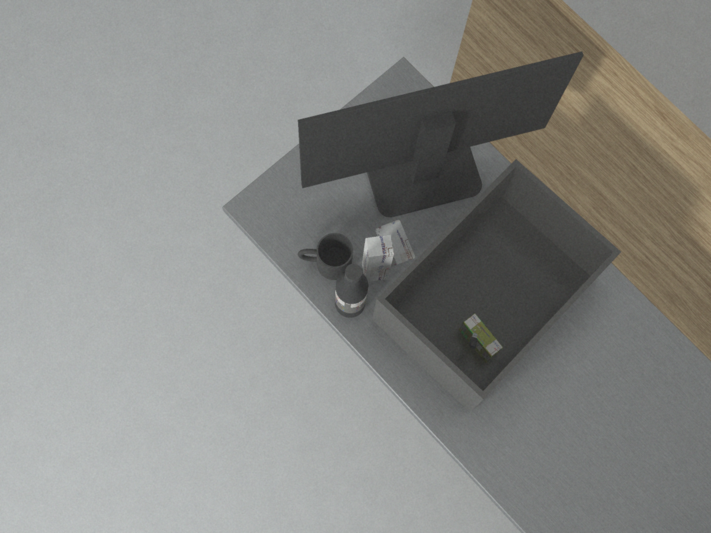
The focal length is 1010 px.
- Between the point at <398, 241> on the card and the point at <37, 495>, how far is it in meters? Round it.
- 1.1m
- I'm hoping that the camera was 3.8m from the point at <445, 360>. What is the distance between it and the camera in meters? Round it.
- 1.8m
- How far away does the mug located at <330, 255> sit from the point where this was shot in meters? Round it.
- 2m
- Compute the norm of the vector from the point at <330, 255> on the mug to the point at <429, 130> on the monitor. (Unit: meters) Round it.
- 0.4m
